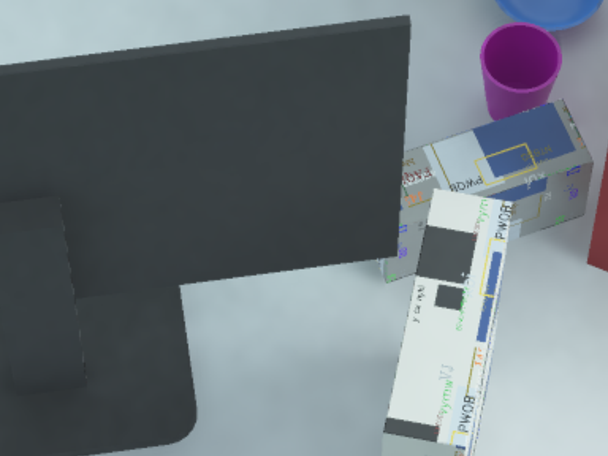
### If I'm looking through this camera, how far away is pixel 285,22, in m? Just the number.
2.51

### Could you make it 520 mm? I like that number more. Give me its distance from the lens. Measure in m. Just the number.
2.51

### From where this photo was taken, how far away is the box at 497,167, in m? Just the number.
2.34

